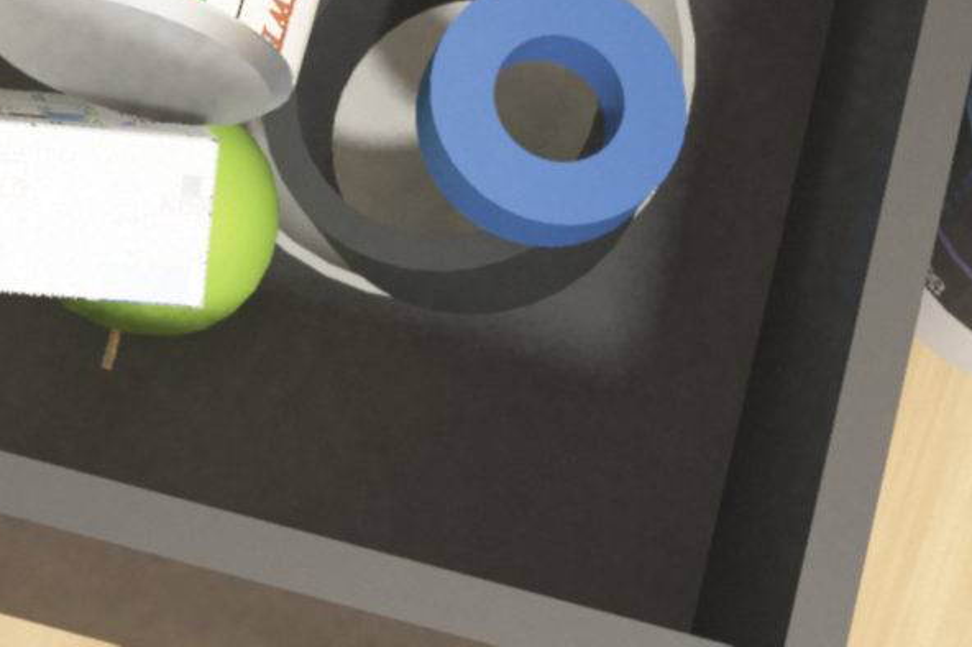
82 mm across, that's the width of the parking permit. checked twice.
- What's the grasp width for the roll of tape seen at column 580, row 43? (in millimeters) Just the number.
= 61
